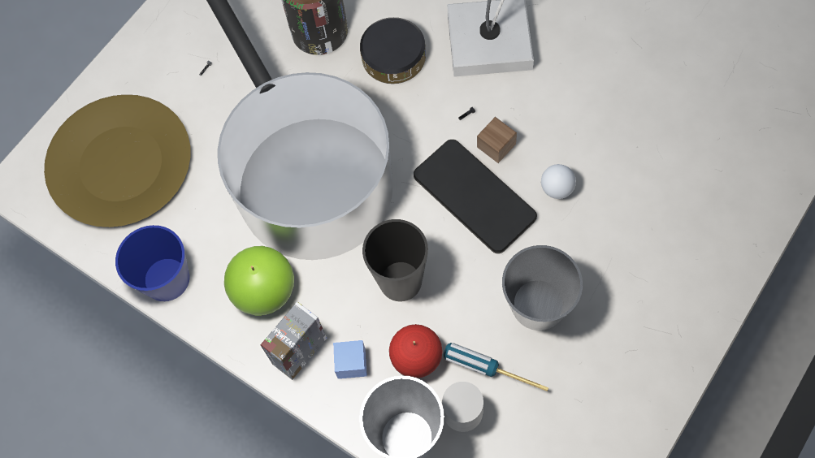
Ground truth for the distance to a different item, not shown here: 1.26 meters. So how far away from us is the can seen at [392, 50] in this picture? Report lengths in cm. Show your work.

Actual size ≈ 8.4 cm
Edge pixels: (360, 50), (425, 50)
Apparent size = 425 - 360 = 65 px
Focal length ≈ 1110 px
Depth = focal length × actual size / apparent size = 1110 × 8.4 / 65 = 143.4 cm
